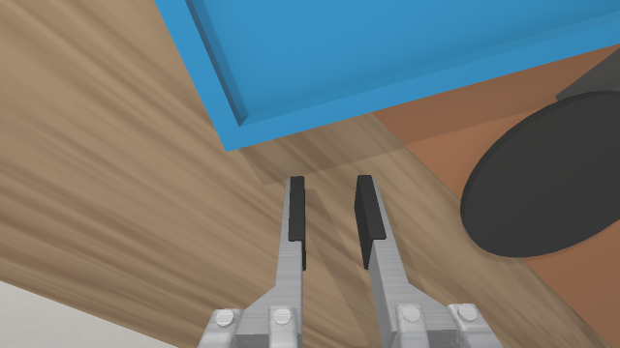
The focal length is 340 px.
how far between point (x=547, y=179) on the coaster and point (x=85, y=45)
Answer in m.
The segment joining point (x=547, y=179) on the coaster and point (x=85, y=45) has a length of 0.185 meters.
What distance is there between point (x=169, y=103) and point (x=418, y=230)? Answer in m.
A straight line from point (x=169, y=103) to point (x=418, y=230) would be 0.125 meters long.
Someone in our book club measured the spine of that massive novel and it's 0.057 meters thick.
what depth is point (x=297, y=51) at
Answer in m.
The camera is separated from point (x=297, y=51) by 0.108 meters.
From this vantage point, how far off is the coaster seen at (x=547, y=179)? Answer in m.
The scene depth at the coaster seen at (x=547, y=179) is 0.148 meters.
